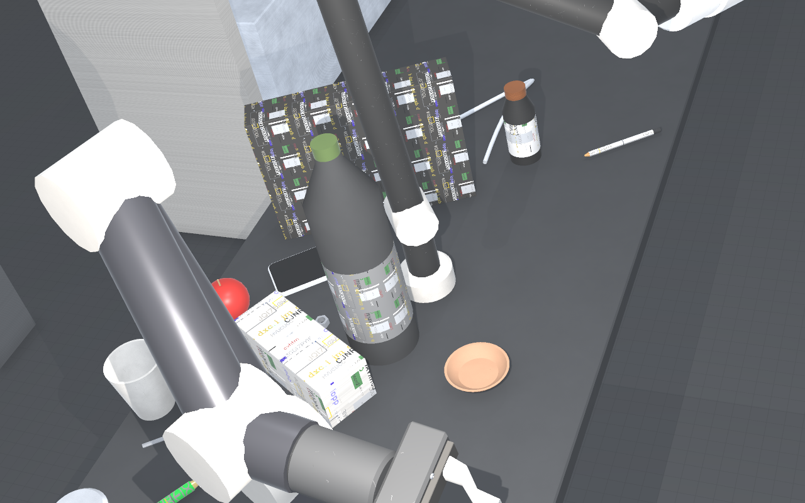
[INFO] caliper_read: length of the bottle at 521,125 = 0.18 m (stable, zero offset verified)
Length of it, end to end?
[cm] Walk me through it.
Actual size = 18.0 cm, as given
There's nothing to calculate: the length is 18.0 cm.
